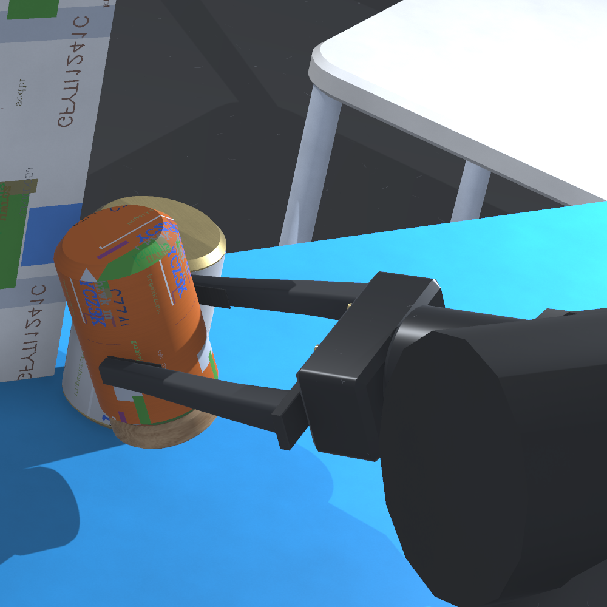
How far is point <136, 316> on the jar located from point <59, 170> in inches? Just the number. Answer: 4.6
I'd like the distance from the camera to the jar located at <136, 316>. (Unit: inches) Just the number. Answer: 47.4
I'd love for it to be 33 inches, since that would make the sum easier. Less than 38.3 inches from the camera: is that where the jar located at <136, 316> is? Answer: no
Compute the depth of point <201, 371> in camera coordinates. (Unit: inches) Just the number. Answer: 48.9
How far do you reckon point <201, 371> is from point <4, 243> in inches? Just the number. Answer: 5.3
